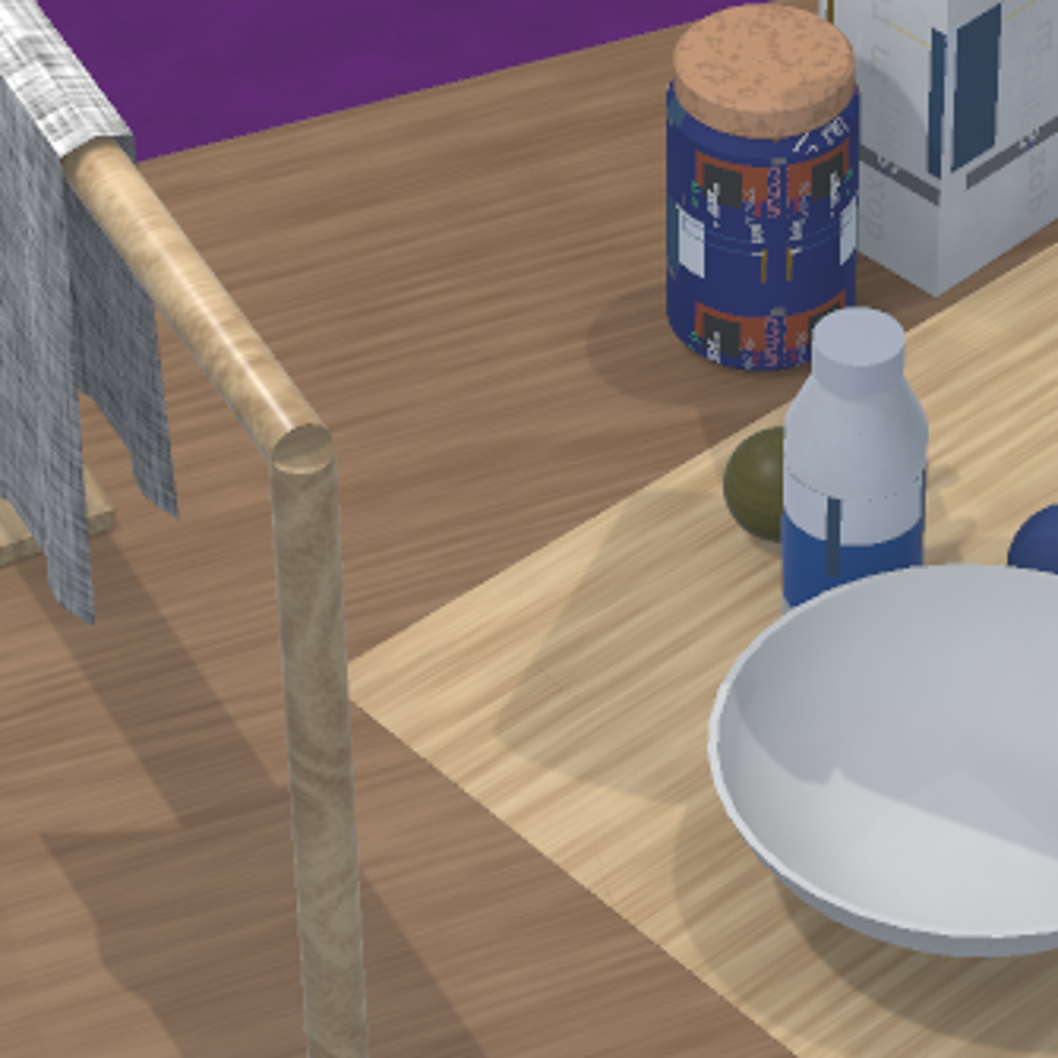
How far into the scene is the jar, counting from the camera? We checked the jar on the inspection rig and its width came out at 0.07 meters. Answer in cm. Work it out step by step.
Actual size = 7.0 cm (given)
Edges: (667, 187), (857, 187)
Apparent size = 857 − 667 = 190 px
Focal length ≈ 5190 px
Distance from the camera = focal length × actual size ÷ apparent size = 5190 × 7.0 ÷ 190 = 191.2 cm
